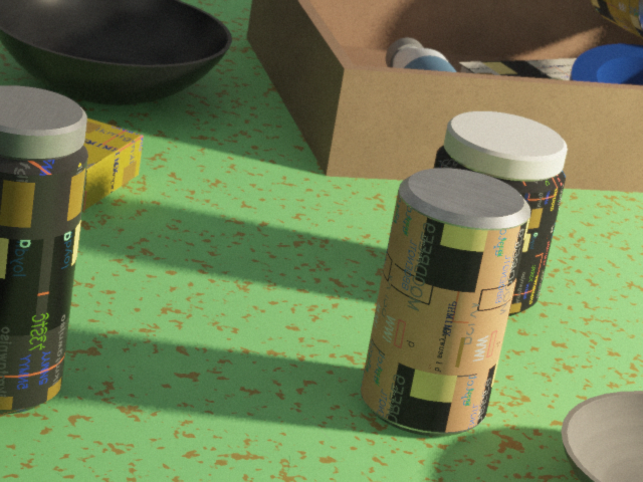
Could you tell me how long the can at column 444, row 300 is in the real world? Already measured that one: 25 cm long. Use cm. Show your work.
Real size ≈ 25.0 cm, as given
So the length is 25.0 cm.
